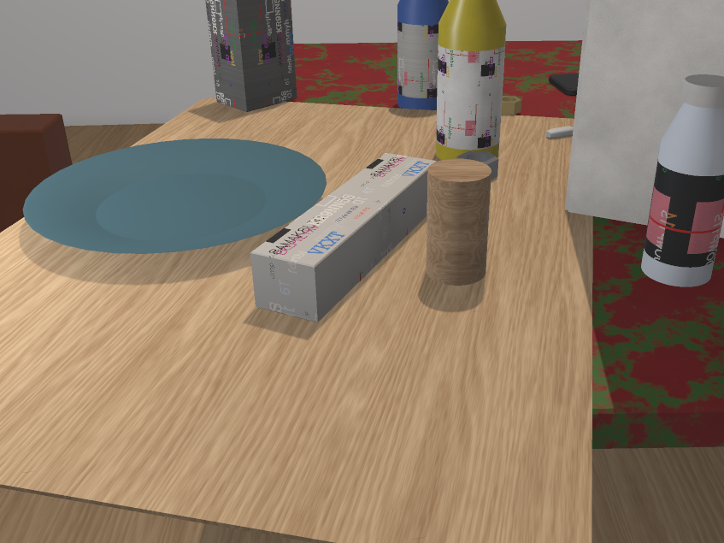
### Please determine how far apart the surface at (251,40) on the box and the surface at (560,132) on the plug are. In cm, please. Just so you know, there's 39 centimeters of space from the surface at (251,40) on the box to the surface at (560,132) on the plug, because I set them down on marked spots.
39 cm

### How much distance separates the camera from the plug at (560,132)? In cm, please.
Around 89.3 cm

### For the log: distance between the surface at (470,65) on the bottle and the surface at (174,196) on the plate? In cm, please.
Around 31.5 cm

